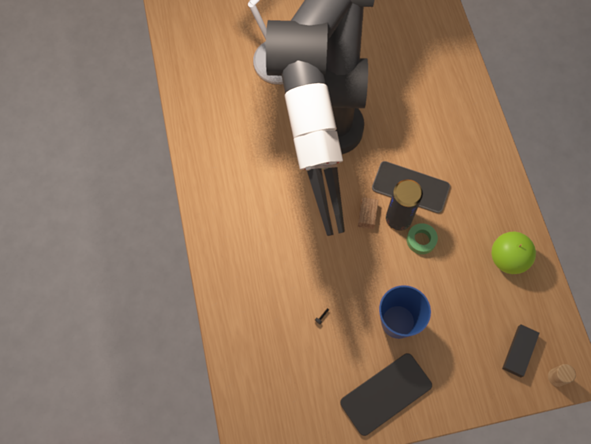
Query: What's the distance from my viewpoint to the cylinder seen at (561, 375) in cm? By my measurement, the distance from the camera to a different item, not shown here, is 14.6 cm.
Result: around 118.2 cm
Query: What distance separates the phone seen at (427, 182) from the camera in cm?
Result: around 136.1 cm
